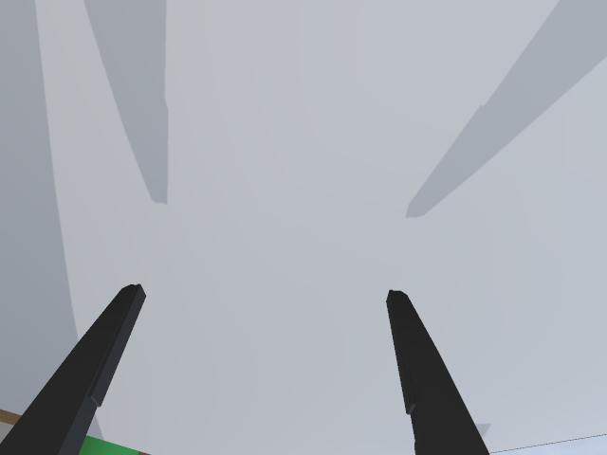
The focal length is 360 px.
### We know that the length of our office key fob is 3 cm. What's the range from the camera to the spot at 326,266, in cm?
11.4 cm.

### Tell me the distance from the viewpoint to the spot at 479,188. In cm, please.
8.9 cm.

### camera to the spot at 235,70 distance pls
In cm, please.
7.1 cm.

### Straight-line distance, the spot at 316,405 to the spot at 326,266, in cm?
12.6 cm.

